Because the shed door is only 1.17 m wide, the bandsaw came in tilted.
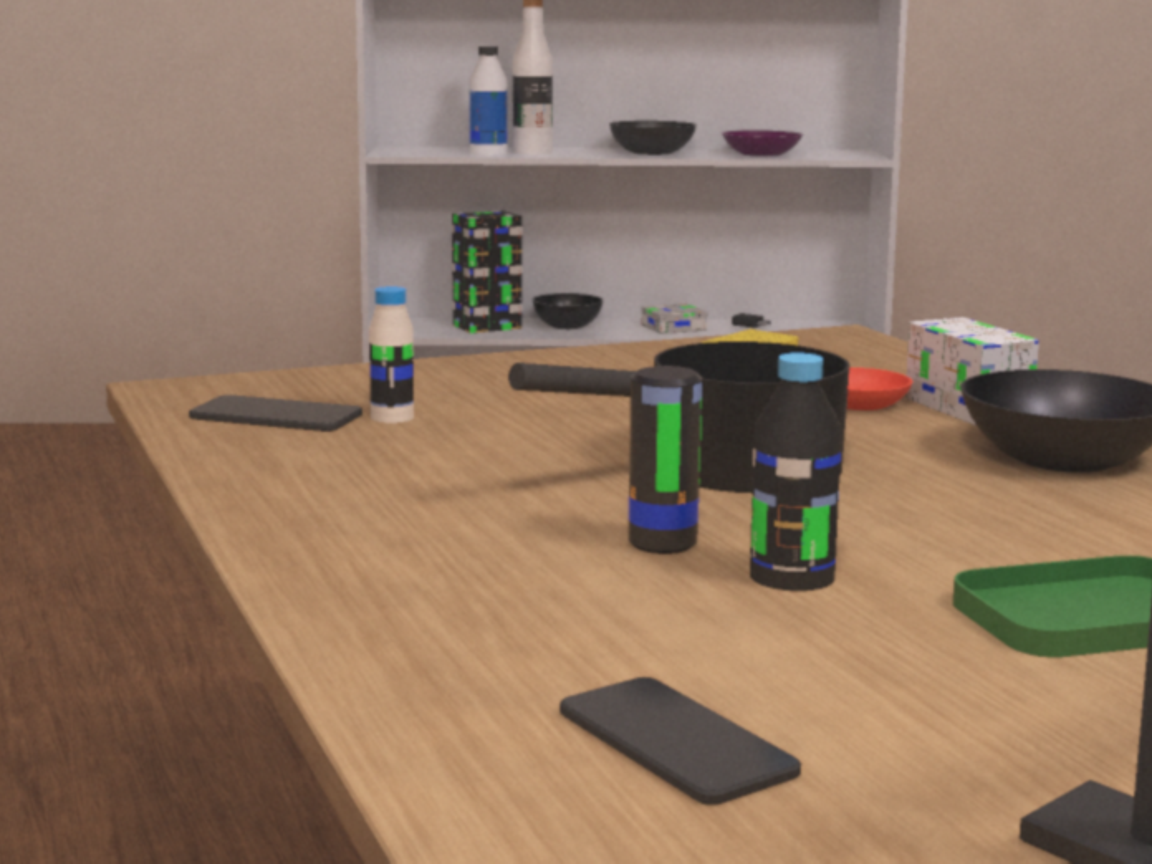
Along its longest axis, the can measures 0.14 m.
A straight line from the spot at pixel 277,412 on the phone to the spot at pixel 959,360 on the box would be 0.66 m long.
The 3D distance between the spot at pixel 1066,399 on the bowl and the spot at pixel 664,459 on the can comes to 0.53 m.
